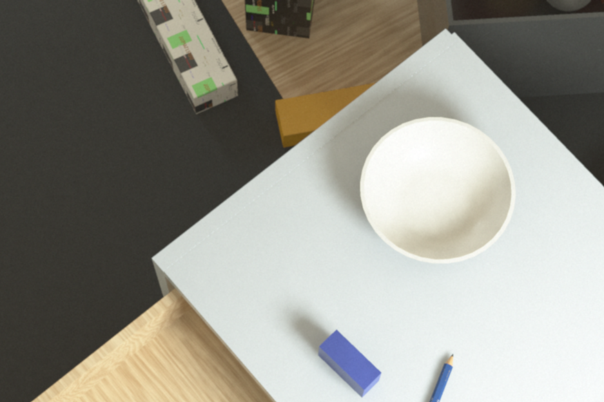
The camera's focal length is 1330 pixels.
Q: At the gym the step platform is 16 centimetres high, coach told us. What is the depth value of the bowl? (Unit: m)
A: 1.055 m
